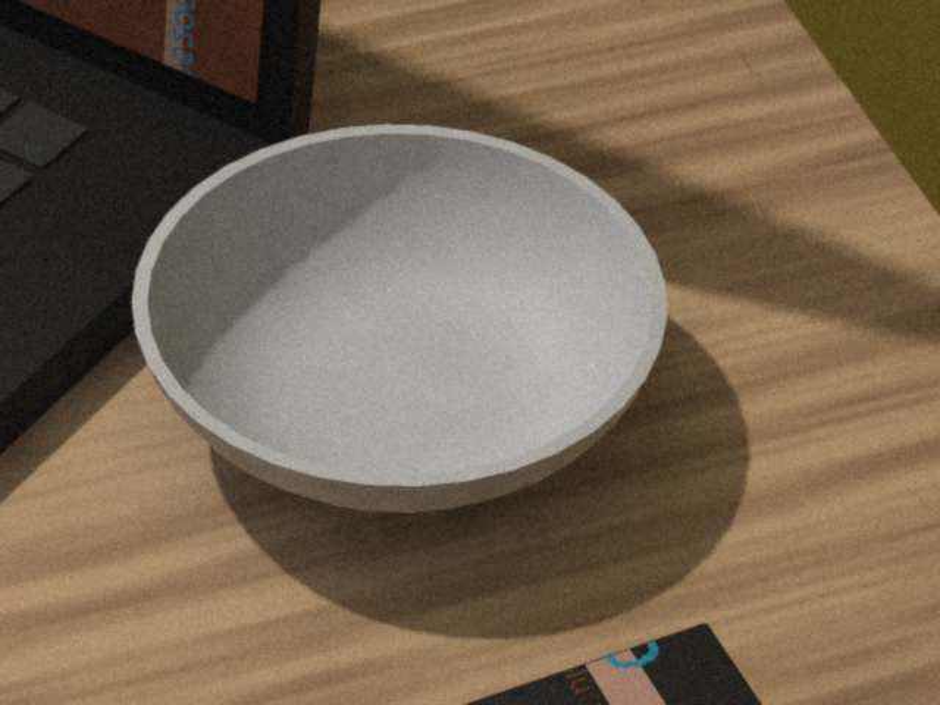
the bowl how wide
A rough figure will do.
About 0.1 metres
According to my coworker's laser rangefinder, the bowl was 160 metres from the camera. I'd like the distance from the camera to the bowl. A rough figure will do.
That 160 metres doesn't fit this picture. I'd estimate 0.6 metres.
